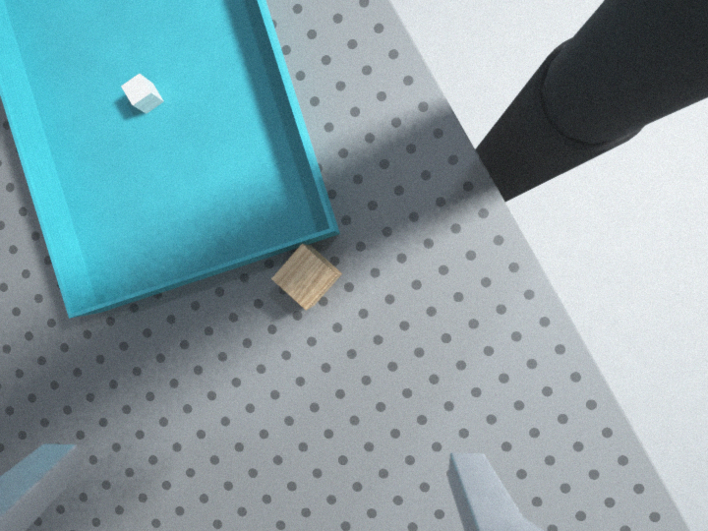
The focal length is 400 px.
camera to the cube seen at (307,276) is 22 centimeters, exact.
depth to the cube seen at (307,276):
22 centimeters
